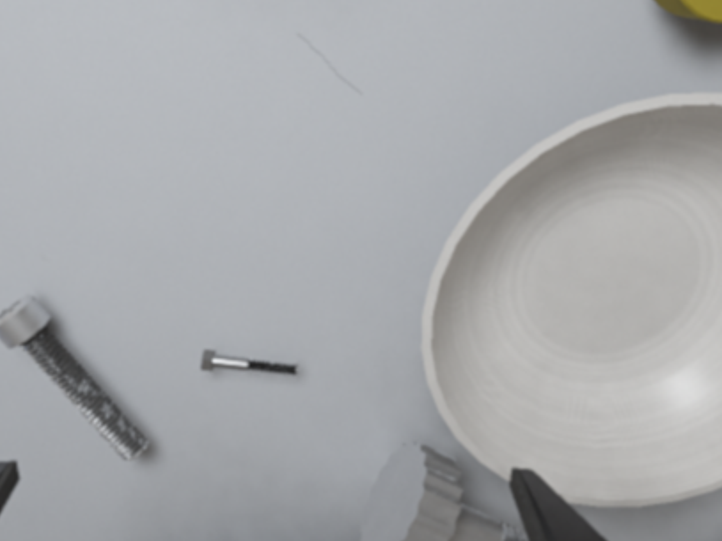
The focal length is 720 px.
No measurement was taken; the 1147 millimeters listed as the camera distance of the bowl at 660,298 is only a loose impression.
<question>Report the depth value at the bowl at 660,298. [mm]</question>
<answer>266 millimeters.</answer>
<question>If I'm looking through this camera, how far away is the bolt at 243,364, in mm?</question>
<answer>267 millimeters.</answer>
